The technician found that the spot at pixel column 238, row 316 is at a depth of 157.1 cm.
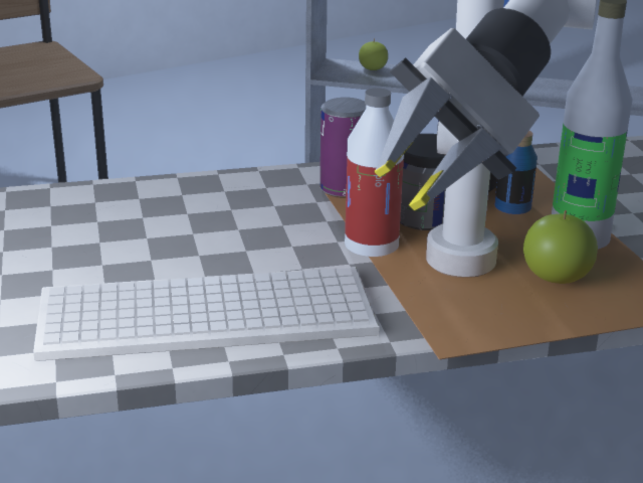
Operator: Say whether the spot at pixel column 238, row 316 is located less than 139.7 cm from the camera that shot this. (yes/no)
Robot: No.
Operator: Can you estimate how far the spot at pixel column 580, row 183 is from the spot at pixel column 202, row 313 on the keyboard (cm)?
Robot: 65.8 cm.
